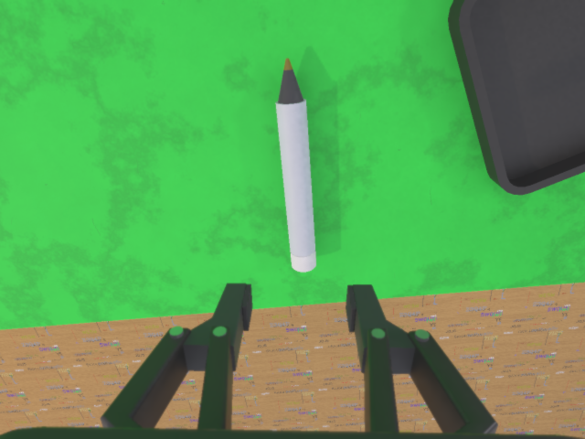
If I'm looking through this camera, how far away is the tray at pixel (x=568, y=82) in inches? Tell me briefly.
The depth of the tray at pixel (x=568, y=82) is 9.4 inches.

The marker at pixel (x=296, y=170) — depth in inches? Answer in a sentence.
In camera coordinates, the marker at pixel (x=296, y=170) has a depth of 9.8 inches.

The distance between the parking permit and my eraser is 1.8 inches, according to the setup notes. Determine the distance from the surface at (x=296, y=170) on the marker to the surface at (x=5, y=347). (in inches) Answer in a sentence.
A straight line from the surface at (x=296, y=170) on the marker to the surface at (x=5, y=347) would be 73.5 inches long.

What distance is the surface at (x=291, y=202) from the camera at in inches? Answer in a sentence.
Measured from the camera, the surface at (x=291, y=202) is 10.3 inches away.

